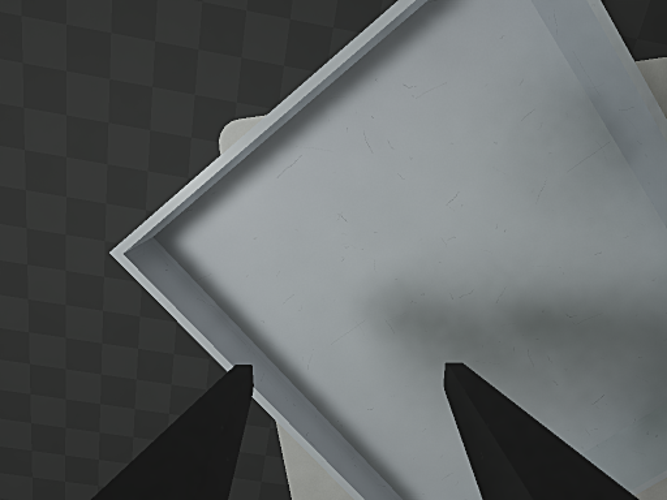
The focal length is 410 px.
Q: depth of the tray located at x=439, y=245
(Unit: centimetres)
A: 21.5 centimetres.
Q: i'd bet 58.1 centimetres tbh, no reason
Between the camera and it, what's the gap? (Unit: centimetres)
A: It's about 21.5 centimetres away.
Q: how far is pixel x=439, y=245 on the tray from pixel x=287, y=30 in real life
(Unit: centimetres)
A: Around 12.8 centimetres.
